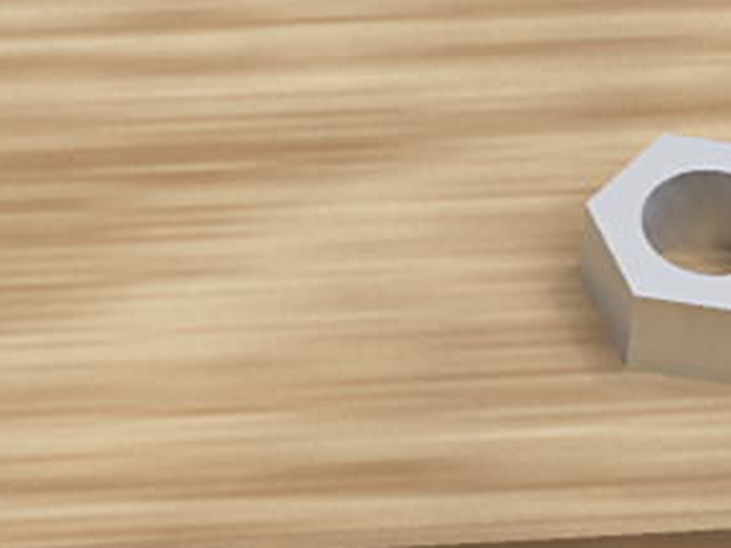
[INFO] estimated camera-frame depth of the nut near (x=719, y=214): 72.2 centimeters
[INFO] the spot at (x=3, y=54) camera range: 74.8 centimeters
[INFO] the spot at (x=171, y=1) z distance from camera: 75.7 centimeters
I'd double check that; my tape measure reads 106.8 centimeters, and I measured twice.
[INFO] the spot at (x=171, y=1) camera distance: 106.8 centimeters
